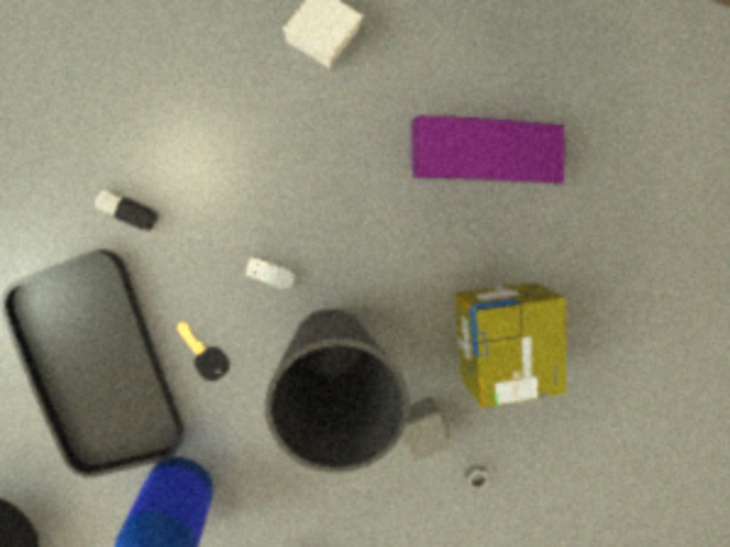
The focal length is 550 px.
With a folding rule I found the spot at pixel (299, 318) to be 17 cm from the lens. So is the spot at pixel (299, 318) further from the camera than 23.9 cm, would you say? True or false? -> False.
